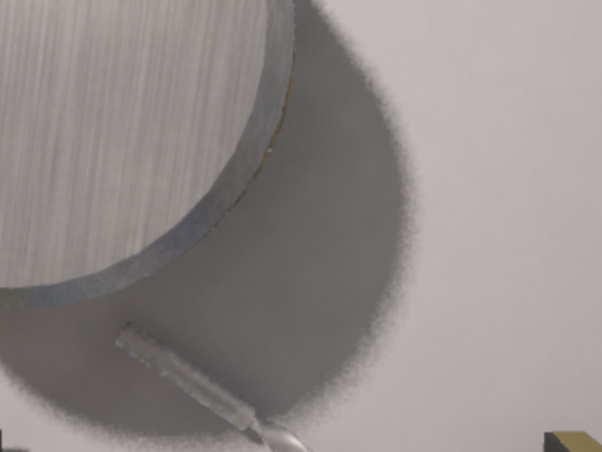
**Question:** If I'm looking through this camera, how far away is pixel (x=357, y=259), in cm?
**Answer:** Roughly 14.5 cm.

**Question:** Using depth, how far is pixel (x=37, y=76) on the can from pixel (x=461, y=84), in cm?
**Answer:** Roughly 7.6 cm.

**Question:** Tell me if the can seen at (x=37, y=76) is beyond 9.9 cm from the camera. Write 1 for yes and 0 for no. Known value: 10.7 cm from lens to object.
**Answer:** 1

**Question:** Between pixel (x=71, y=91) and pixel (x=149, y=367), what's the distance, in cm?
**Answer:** Roughly 6.2 cm.

